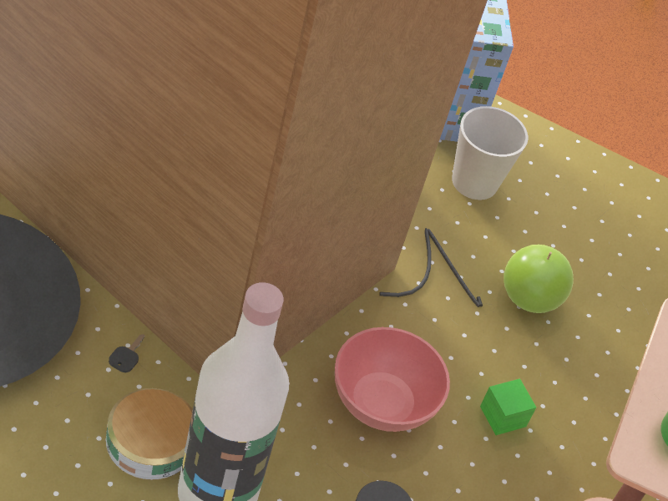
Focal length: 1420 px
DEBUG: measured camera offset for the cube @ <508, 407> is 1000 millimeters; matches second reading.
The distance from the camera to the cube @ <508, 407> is 1000 millimeters.
